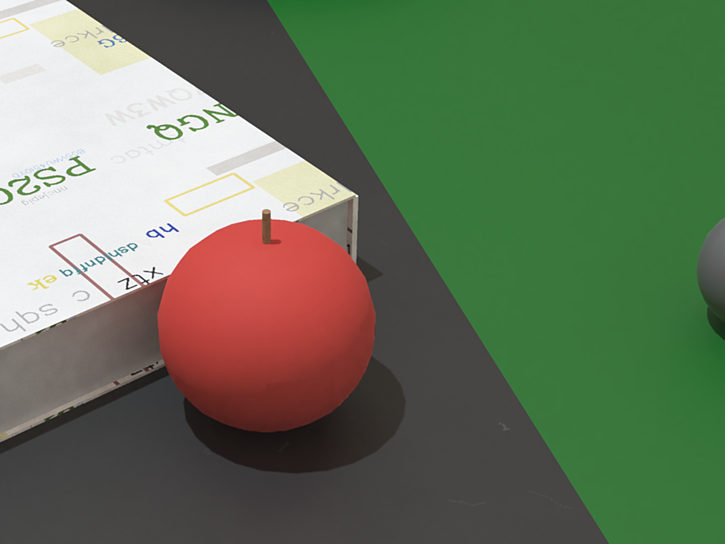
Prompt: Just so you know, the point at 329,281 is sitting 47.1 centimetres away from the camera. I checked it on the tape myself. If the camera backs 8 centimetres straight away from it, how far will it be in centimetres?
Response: 55.1

